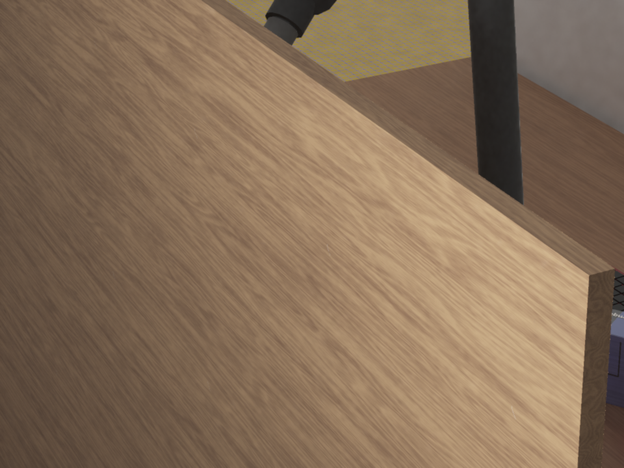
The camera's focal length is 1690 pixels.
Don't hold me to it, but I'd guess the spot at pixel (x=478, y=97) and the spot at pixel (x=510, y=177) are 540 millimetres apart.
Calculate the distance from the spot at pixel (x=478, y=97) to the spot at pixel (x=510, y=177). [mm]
about 108 millimetres
